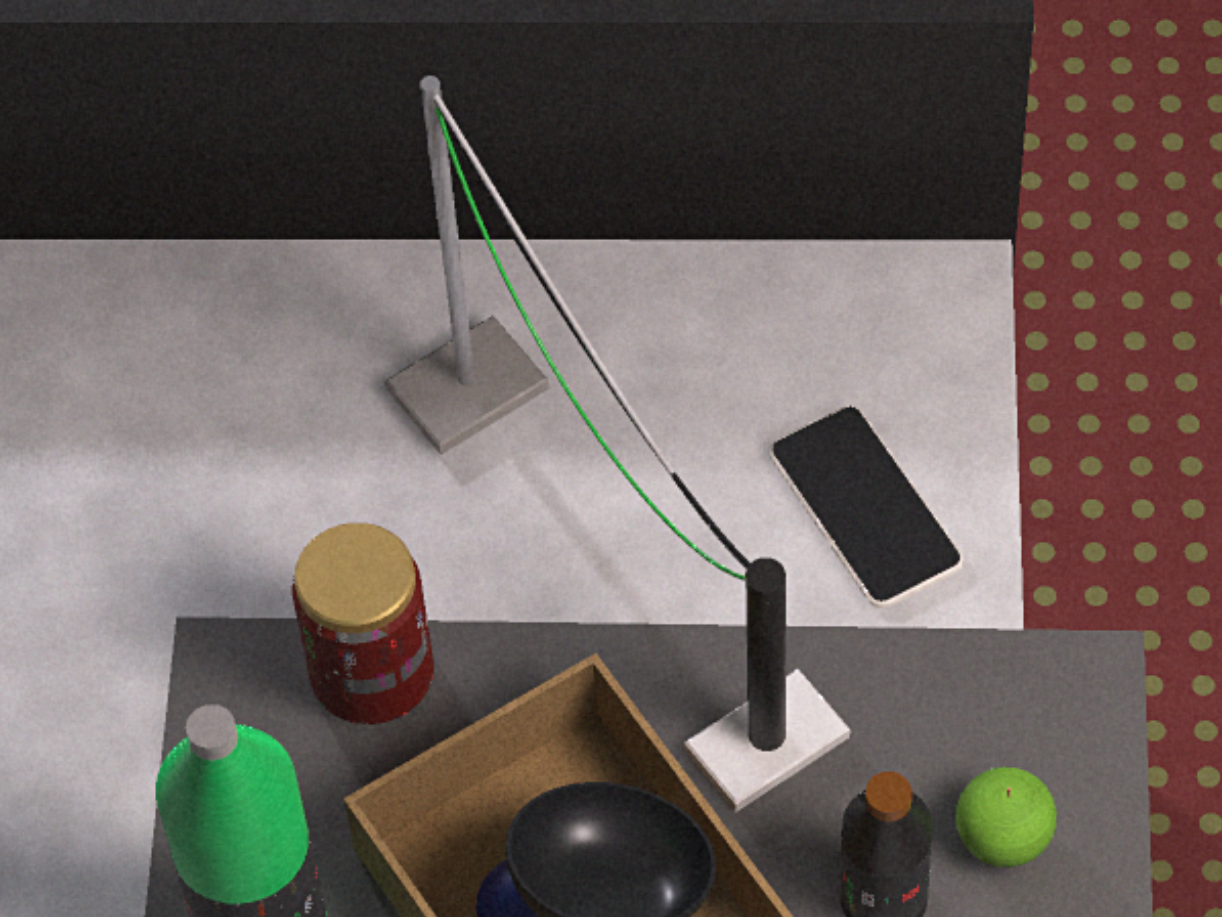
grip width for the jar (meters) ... 0.08
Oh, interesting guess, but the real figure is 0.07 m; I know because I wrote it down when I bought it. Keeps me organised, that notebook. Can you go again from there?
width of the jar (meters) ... 0.07
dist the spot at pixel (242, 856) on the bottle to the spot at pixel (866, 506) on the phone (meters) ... 0.5
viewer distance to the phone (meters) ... 2.46
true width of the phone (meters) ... 0.06
